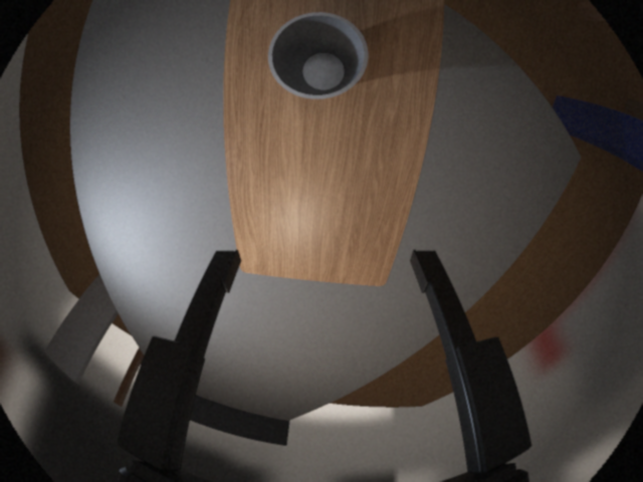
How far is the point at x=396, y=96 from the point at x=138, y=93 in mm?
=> 366
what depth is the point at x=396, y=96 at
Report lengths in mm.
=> 213
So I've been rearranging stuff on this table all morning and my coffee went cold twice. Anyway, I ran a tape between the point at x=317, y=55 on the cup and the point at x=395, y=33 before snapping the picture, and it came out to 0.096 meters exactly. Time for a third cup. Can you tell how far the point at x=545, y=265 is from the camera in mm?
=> 1479
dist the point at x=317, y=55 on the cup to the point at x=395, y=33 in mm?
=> 96
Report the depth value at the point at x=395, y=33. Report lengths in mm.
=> 167
